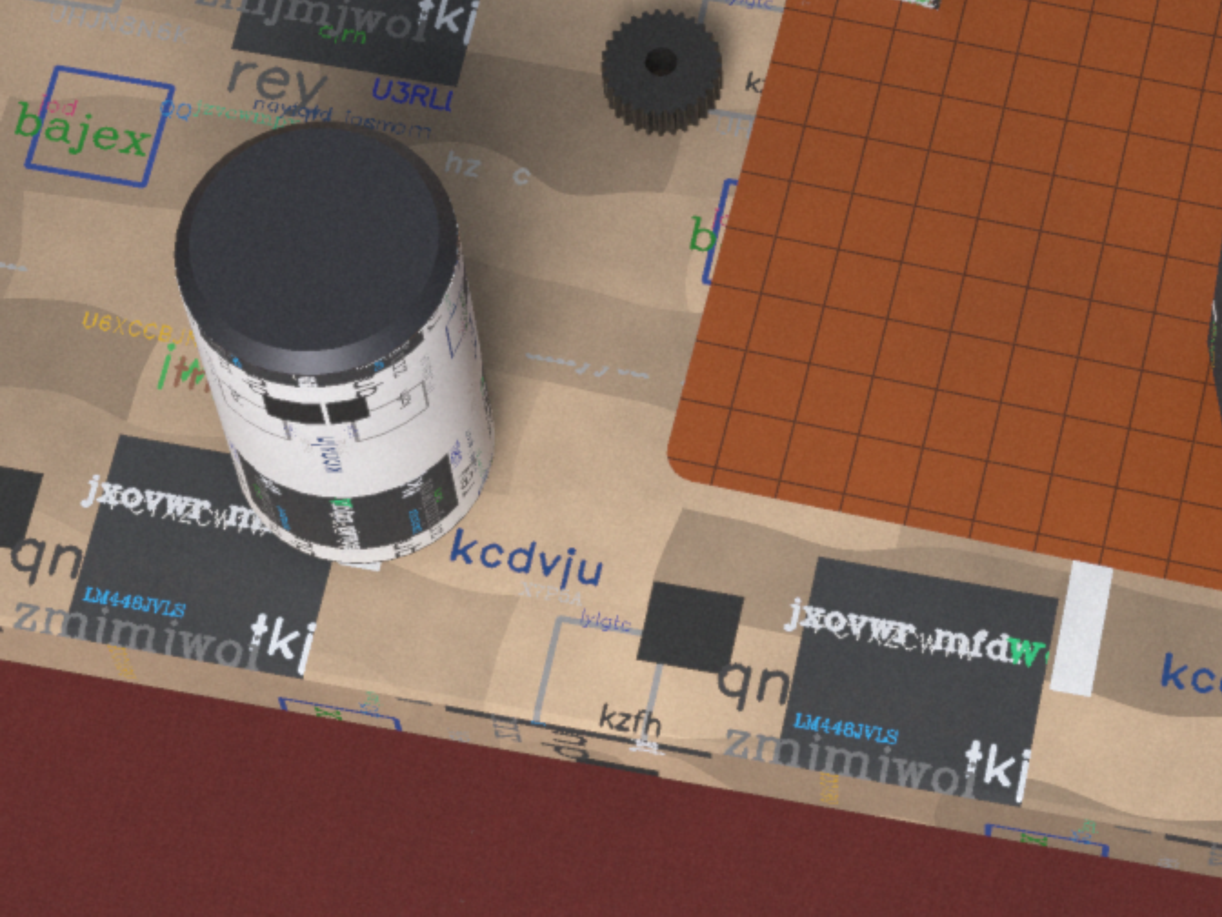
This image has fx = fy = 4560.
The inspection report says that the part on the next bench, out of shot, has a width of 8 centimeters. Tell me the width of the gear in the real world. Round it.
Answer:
3 centimeters.
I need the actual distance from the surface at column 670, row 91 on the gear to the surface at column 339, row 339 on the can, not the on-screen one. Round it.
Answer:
18 centimeters.
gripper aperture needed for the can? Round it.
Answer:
6 centimeters.
